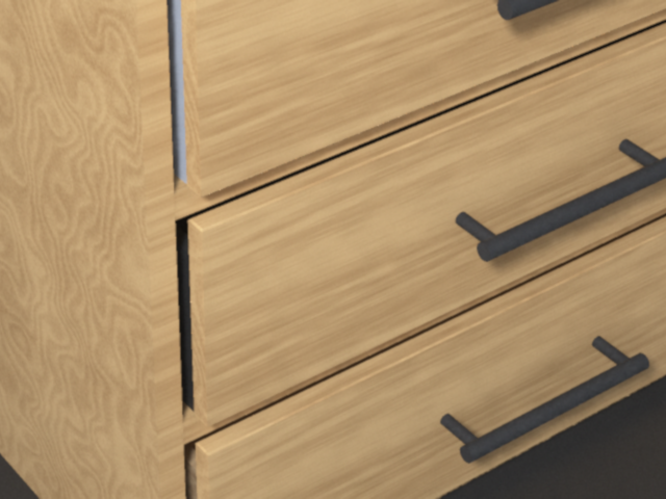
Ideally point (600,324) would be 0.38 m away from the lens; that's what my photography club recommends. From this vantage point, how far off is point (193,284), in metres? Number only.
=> 0.902
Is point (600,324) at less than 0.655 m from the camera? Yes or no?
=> No
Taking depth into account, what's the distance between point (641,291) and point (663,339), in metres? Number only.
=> 0.059
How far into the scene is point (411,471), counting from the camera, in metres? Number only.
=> 1.085
